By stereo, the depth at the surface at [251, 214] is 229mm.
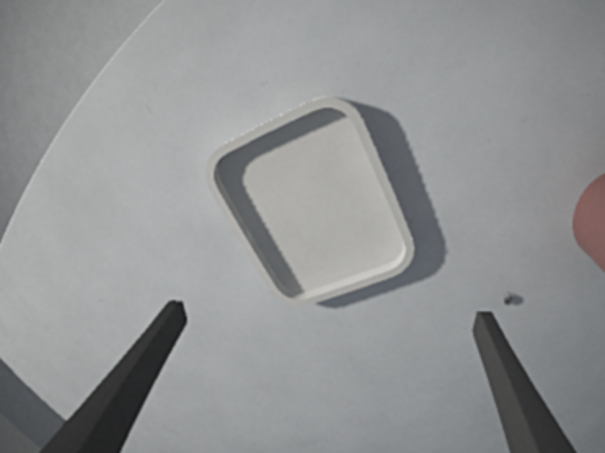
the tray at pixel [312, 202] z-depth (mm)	220
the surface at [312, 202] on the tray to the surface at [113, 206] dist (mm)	146
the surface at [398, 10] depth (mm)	168
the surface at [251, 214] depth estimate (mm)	229
